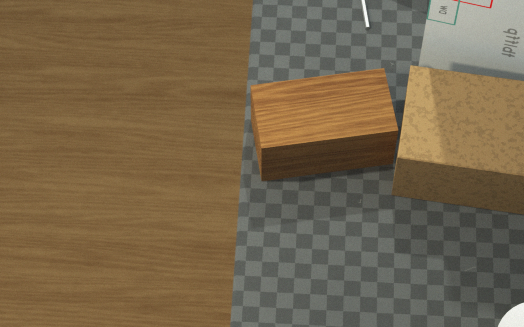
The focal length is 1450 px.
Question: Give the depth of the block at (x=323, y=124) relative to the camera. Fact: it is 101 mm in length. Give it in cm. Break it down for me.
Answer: Actual size = 10.1 cm (as stated)
Endpoints: (253, 133), (394, 114)
Apparent size = sqrt((394 - 253)**2 + (133 - 114)**2) = 142 px
Distance = focal length * actual size / apparent size = 1450 * 10.1 / 142 = 103.1 cm
